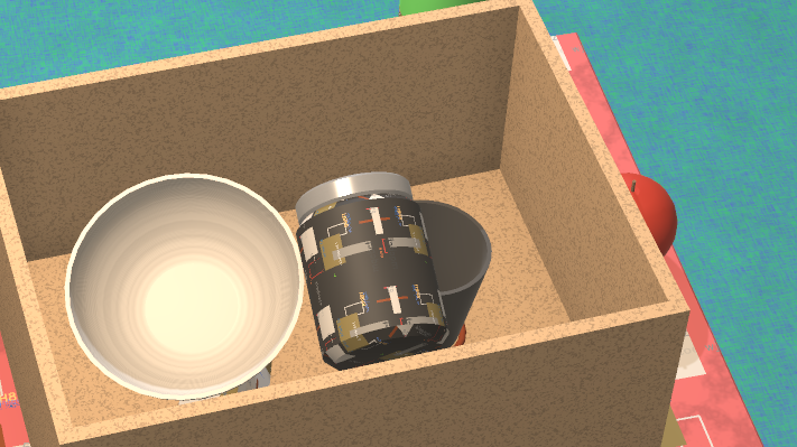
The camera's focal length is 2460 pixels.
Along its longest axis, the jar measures 0.12 meters.
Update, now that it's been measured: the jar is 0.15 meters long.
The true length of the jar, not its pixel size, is 0.15 meters.
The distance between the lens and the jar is 1.93 meters.
